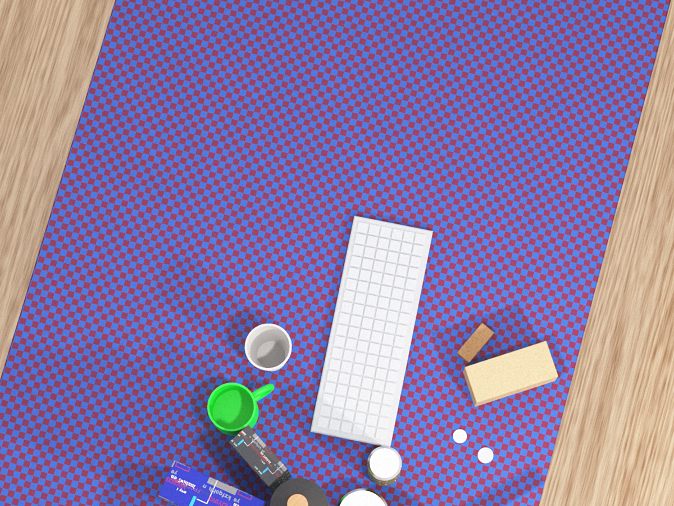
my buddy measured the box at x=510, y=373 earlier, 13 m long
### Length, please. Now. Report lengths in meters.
That 13 m doesn't fit this picture. I'd estimate 0.14 m.

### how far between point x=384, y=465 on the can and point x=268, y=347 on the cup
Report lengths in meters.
Around 0.3 m

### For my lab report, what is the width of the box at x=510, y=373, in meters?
Around 0.06 m

